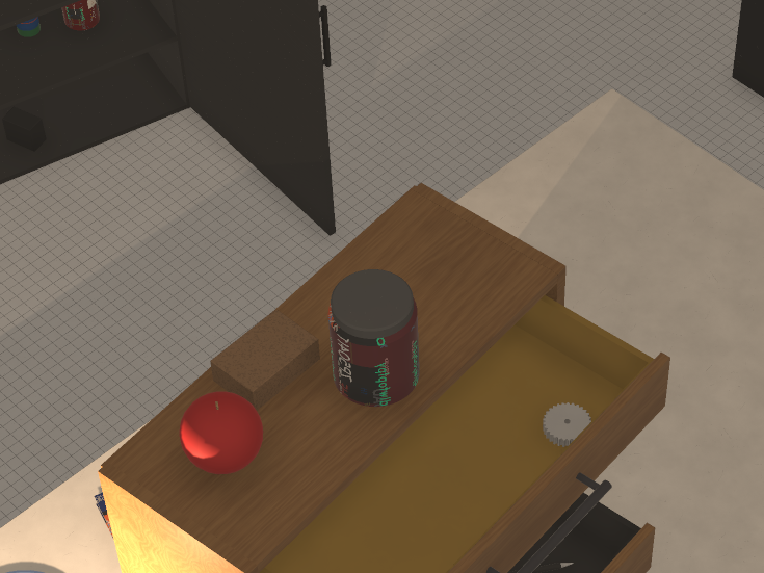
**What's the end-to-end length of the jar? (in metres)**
0.14 m.

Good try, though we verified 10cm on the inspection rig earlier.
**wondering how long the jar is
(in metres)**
It's 0.1 m.

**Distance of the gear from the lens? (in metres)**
It's 1.65 m away.

